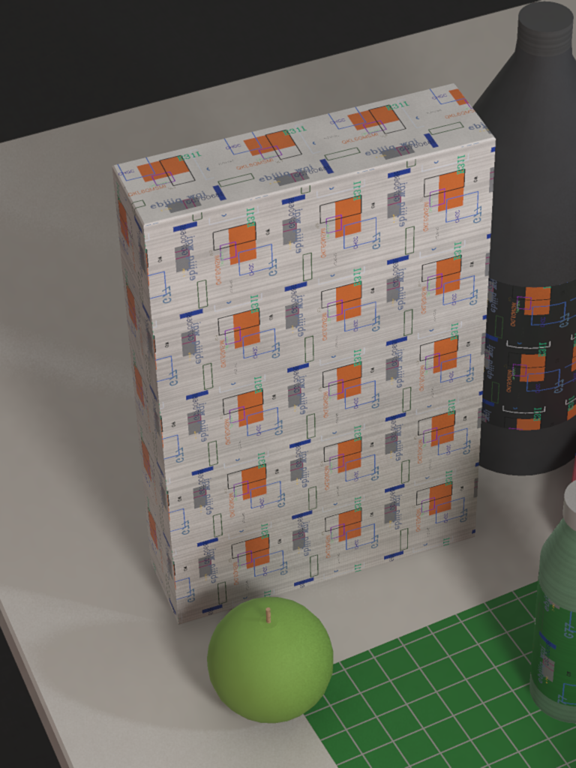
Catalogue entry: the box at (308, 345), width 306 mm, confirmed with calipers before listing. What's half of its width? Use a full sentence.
That would be 153 mm.
